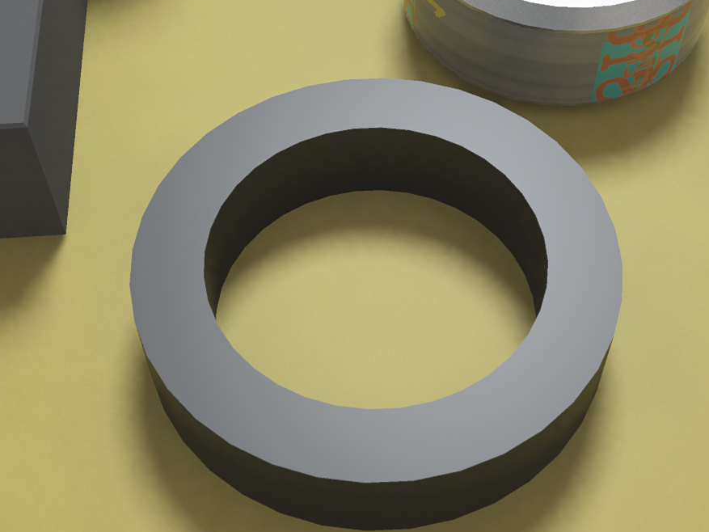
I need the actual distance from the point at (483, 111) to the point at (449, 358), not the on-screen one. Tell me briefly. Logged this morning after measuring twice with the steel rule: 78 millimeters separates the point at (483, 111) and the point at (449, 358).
Straight line: 78 millimeters.
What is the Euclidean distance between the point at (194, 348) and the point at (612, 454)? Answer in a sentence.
I get 121 millimeters.
